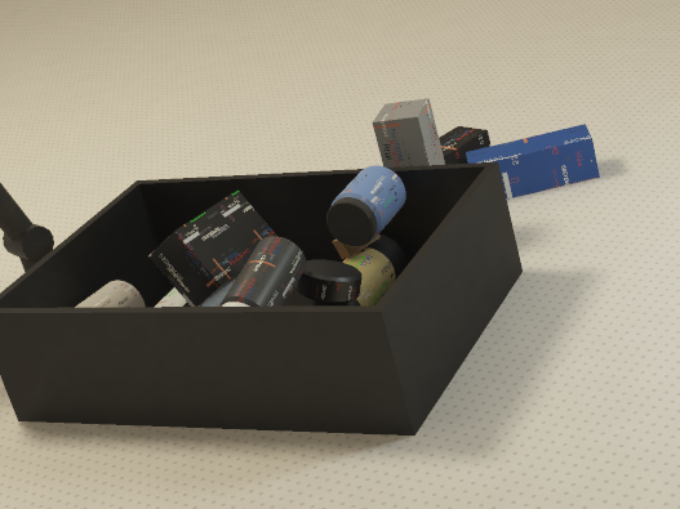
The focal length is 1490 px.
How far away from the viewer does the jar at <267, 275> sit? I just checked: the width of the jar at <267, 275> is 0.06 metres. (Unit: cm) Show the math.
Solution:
Physical size ≈ 6.0 cm (as stated)
Edges: (244, 266), (290, 294)
Apparent size = sqrt((290 - 244)^2 + (294 - 266)^2) = 54 px
Depth = focal length * physical size / apparent size = 1490 * 6.0 / 54 = 165.6 cm
